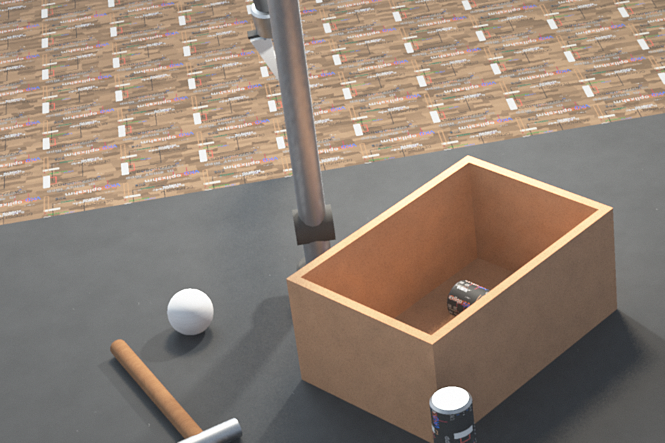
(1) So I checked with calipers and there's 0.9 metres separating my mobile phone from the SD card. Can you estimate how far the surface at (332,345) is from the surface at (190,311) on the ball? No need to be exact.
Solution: 0.3 metres
